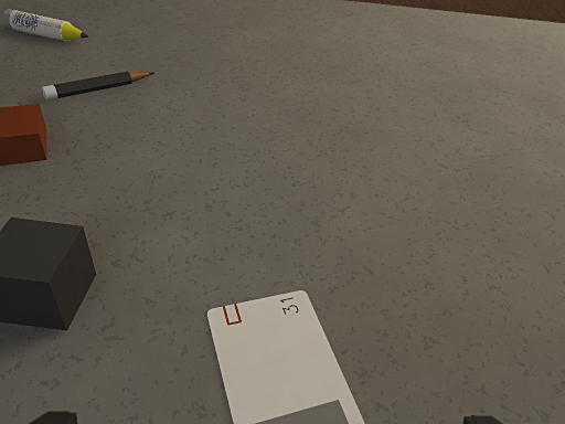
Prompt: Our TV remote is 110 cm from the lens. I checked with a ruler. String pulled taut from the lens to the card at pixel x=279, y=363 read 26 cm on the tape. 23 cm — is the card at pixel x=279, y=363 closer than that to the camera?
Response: Nope.

